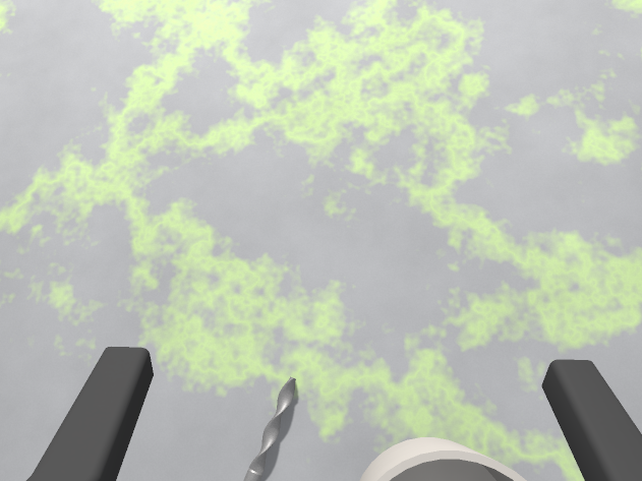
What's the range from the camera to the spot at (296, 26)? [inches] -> 13.9 inches or so.
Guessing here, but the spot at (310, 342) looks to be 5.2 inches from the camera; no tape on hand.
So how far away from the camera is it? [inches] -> Close to 11.5 inches.
